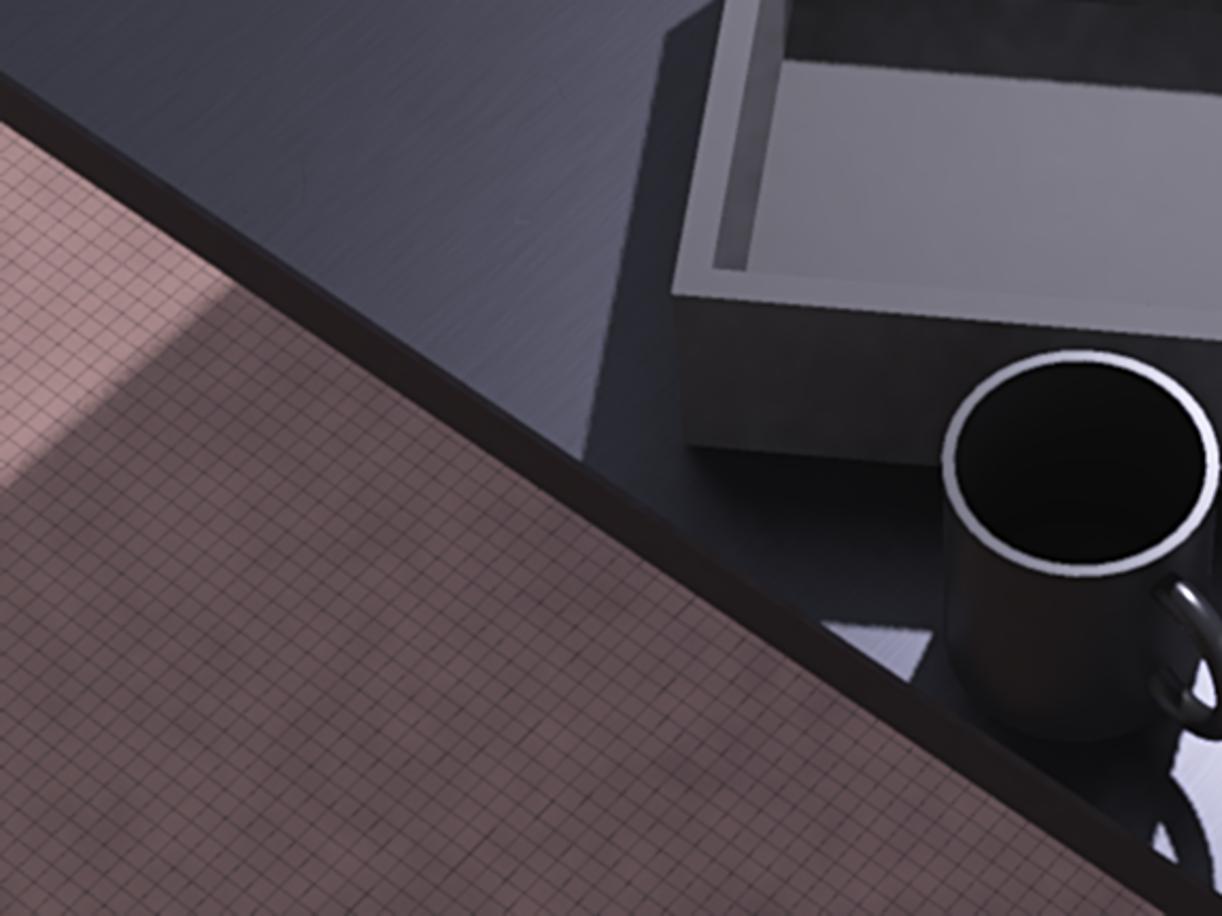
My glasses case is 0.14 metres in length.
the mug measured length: 0.11 metres
